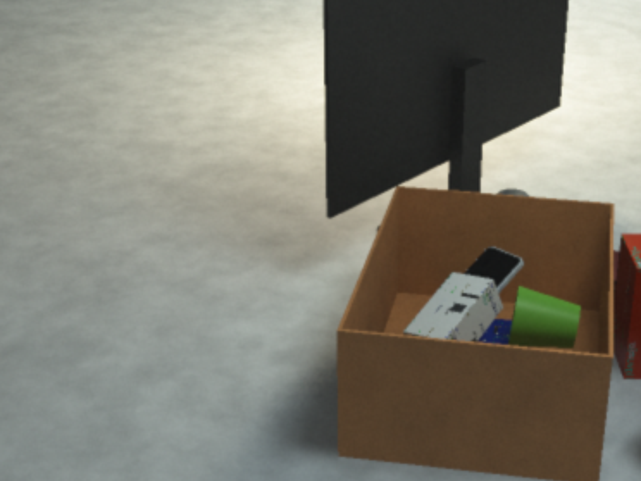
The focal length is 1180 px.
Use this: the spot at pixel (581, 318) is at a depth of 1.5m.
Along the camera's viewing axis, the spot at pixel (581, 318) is 1.5m out.
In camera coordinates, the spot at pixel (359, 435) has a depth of 1.24m.
